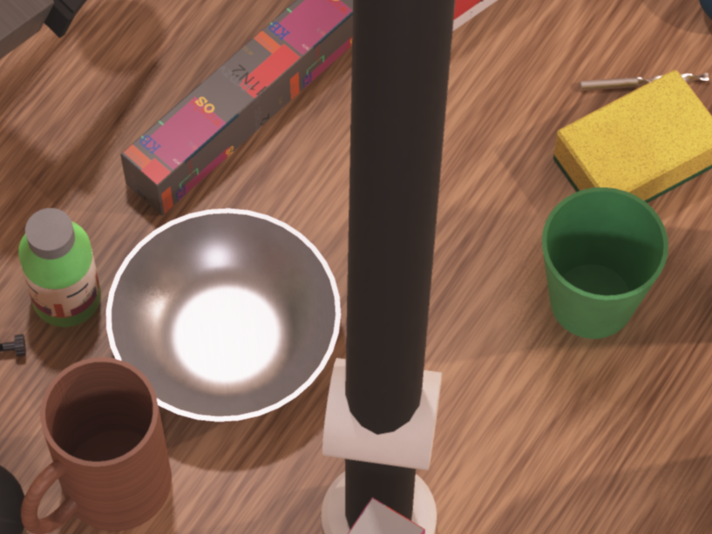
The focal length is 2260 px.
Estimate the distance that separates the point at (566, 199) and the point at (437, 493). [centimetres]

20.6 centimeters

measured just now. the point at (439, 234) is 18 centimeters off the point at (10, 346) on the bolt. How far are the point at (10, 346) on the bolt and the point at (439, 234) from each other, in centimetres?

18 centimeters

